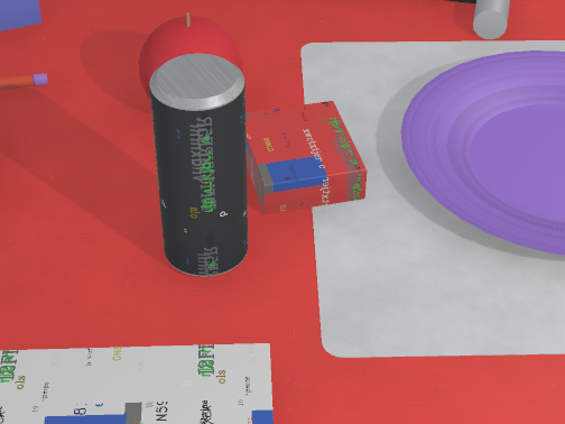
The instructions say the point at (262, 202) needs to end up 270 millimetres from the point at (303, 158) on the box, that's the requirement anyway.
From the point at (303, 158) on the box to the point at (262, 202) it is 40 millimetres.
